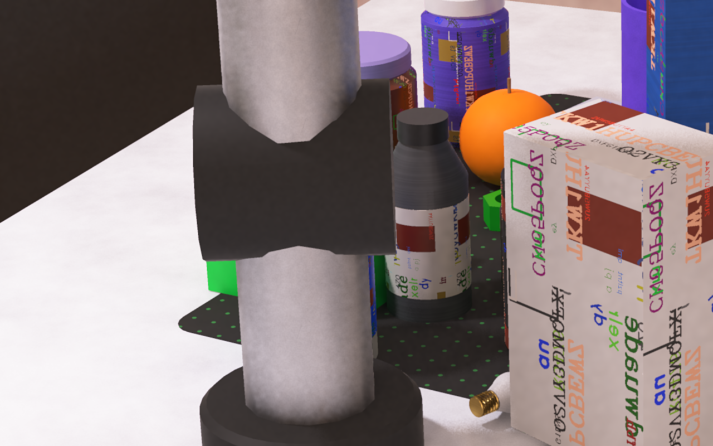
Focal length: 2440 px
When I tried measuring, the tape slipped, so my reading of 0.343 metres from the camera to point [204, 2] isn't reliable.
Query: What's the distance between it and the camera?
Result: About 2.056 metres
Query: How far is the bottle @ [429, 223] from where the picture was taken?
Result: About 1.404 metres
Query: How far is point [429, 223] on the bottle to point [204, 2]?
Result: About 0.699 metres
